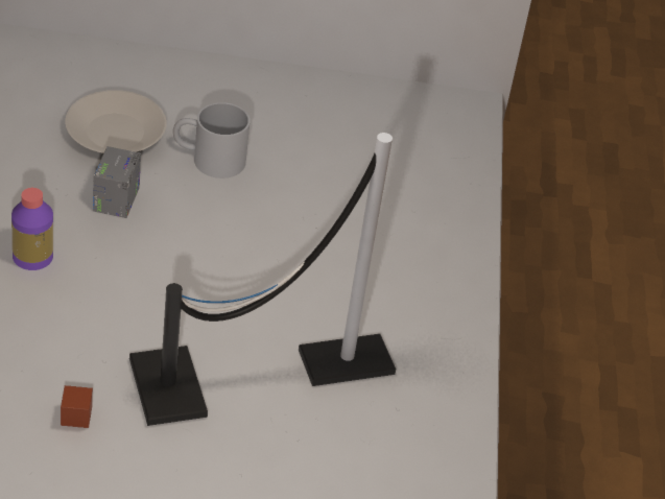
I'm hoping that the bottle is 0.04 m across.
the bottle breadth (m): 0.06
